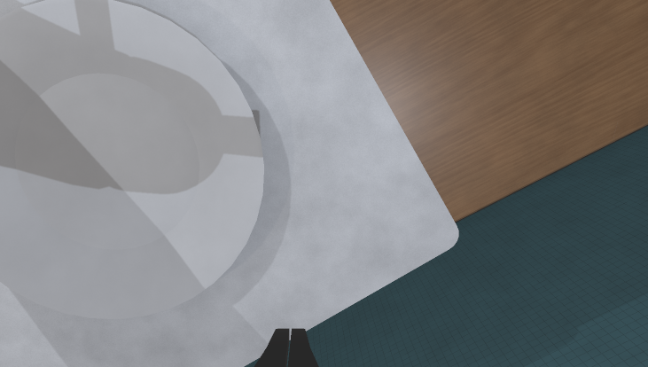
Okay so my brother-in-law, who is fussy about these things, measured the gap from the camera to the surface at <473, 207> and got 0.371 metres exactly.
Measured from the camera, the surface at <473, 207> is 0.371 metres away.
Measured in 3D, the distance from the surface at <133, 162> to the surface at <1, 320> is 0.159 metres.
